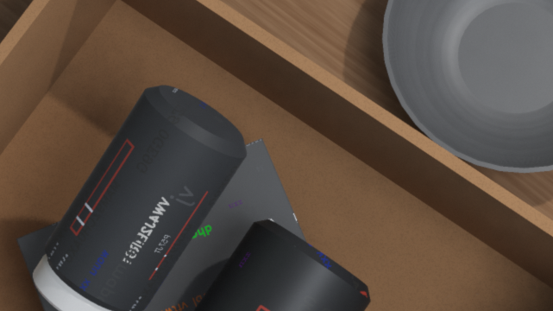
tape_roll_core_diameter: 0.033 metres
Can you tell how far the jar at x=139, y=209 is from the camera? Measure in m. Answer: roughly 1.2 metres
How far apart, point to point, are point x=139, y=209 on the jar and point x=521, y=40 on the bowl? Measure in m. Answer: roughly 0.31 metres
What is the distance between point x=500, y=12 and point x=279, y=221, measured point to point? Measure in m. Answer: roughly 0.22 metres
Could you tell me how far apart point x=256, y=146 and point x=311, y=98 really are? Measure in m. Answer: roughly 0.04 metres
